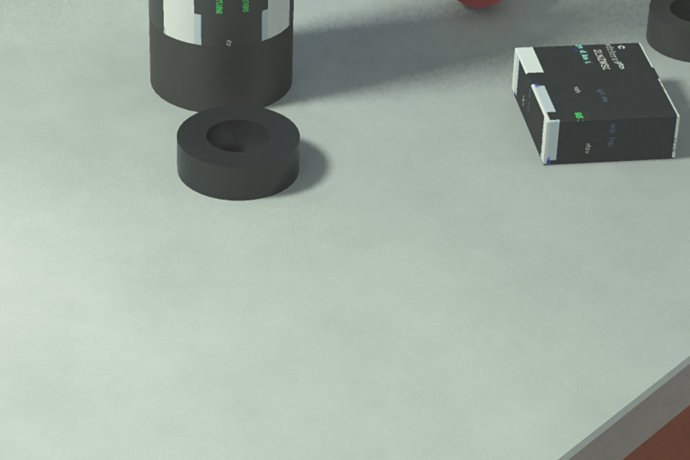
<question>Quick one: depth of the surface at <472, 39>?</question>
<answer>1247mm</answer>
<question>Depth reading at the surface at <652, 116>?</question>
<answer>1128mm</answer>
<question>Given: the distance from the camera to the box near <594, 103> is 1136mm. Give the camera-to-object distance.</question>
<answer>1136mm</answer>
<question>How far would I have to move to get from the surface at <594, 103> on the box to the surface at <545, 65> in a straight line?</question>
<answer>45mm</answer>
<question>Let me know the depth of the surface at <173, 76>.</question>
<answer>1166mm</answer>
